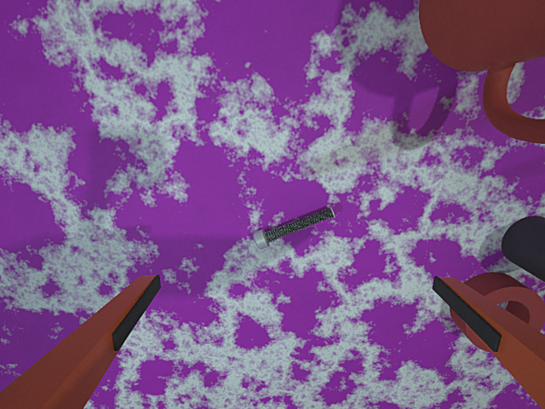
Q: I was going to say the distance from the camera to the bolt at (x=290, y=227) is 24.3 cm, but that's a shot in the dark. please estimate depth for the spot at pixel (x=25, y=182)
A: 19.2 cm.
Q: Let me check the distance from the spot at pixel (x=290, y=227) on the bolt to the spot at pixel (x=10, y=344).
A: About 24.3 cm, straight-line.
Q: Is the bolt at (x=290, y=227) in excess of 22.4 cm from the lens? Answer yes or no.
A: no
